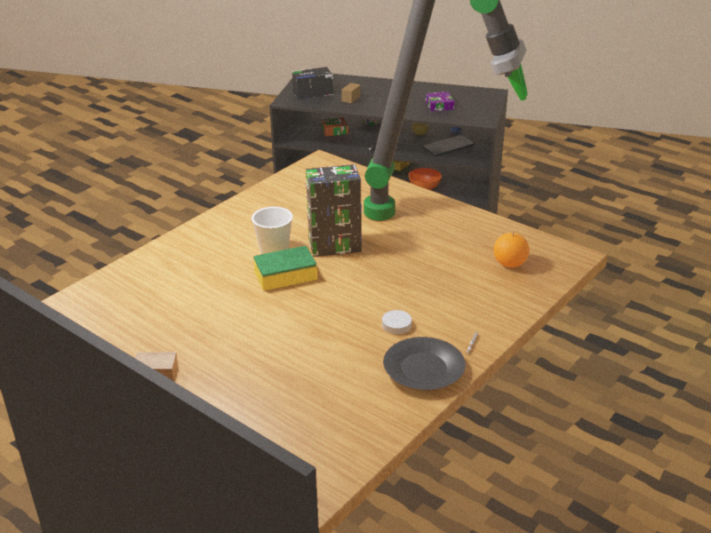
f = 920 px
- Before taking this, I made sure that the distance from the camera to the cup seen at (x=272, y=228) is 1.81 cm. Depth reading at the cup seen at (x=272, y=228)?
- 1.81 cm can't be right. It looks like about 1.81 meters.
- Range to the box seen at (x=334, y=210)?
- ~1.82 meters
